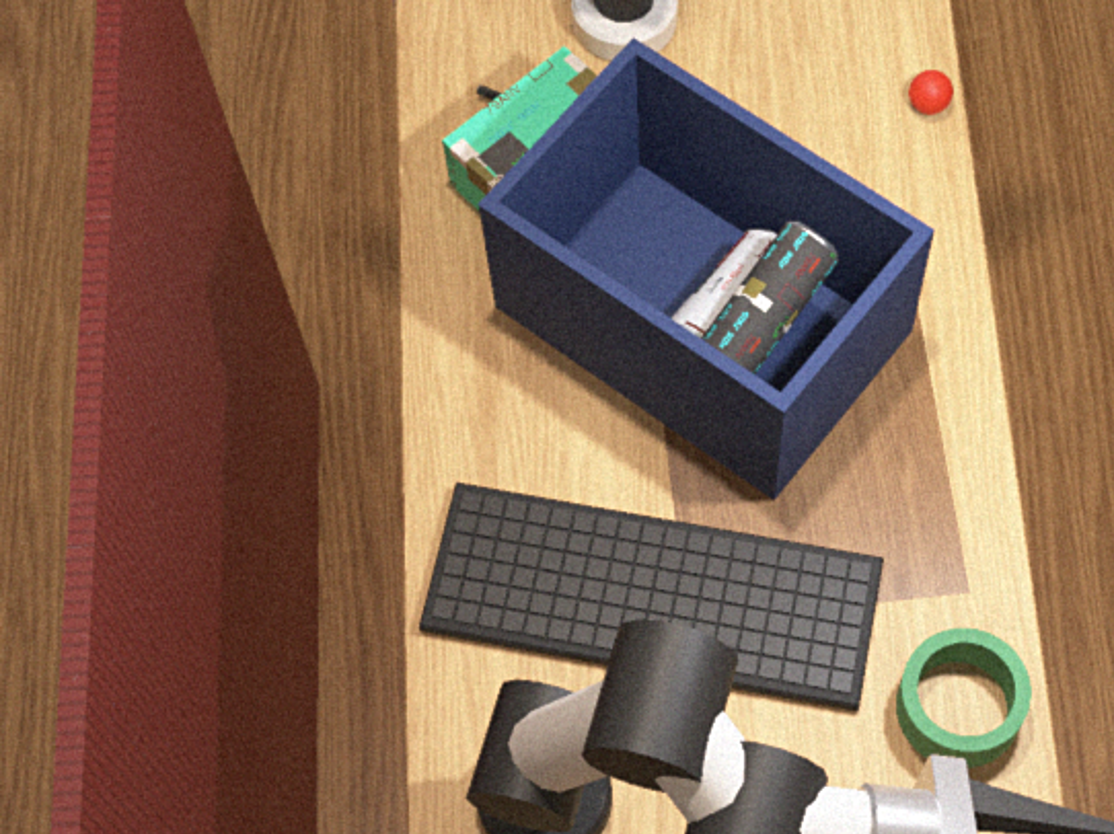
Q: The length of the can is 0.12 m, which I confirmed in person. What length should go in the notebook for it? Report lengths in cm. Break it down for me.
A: True size = 12.0 cm, as given
There's nothing to calculate: the length is 12.0 cm.
